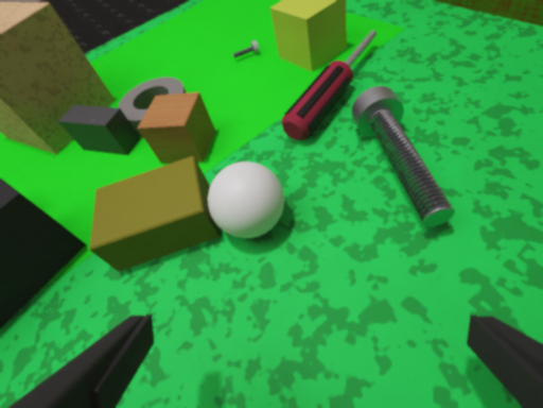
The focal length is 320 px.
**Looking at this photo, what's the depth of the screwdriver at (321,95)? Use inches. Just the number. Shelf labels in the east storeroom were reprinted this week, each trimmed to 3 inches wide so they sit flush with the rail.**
9

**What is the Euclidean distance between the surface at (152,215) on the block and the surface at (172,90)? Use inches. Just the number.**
5

